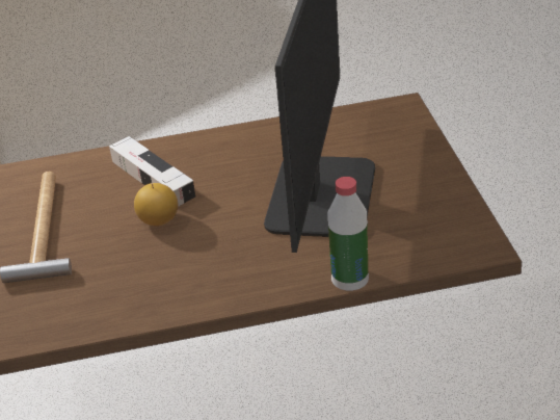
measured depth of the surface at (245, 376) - 2.25 meters
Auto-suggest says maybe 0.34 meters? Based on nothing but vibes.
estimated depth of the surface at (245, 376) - 2.25 meters
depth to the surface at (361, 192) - 1.69 meters
